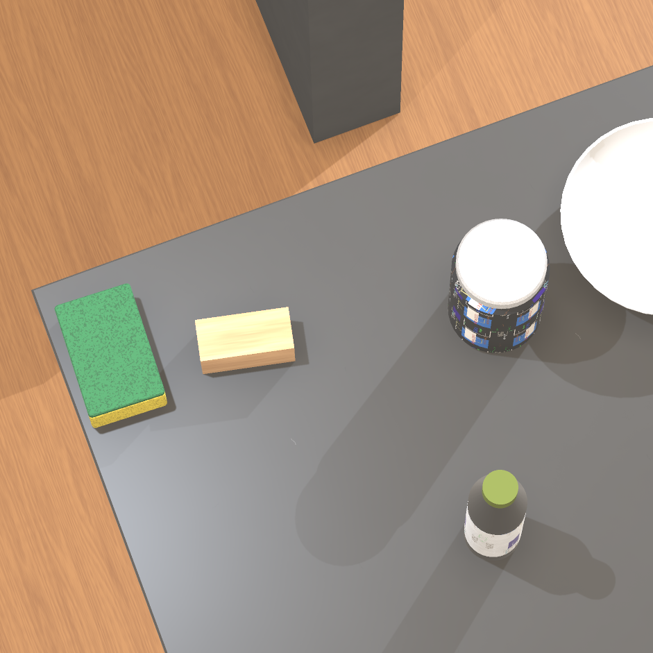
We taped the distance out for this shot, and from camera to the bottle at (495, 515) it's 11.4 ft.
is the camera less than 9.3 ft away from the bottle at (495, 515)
no
